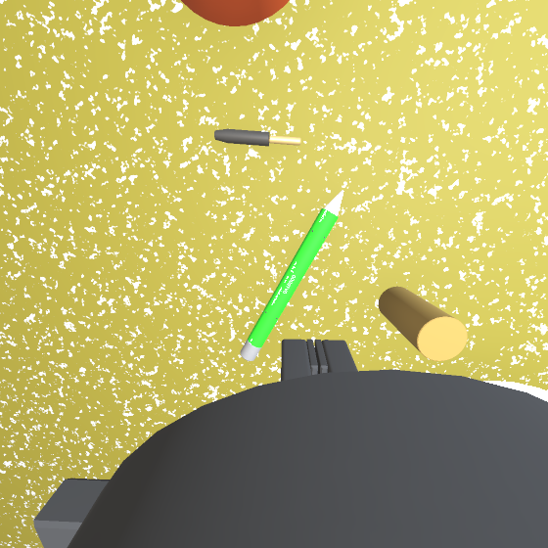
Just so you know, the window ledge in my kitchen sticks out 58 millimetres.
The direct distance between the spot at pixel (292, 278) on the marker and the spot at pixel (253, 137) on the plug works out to 82 millimetres.
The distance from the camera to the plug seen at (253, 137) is 139 millimetres.
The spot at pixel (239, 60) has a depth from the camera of 137 millimetres.
